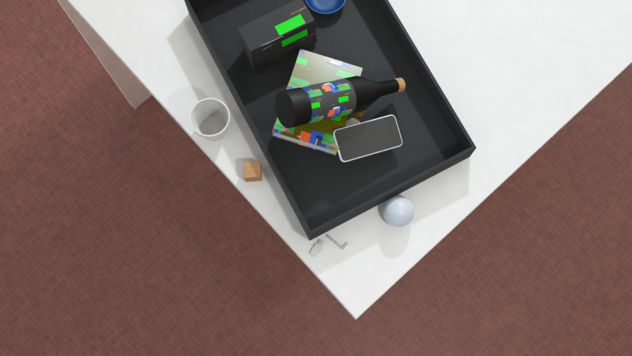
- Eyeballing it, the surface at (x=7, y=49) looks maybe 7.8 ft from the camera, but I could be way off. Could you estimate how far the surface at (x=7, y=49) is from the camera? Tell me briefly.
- Its depth is about 9.1 ft.
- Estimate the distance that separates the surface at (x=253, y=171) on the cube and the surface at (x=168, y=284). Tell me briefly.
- About 3.4 ft apart.
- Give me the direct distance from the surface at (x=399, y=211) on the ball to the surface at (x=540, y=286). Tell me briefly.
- ~3.7 ft
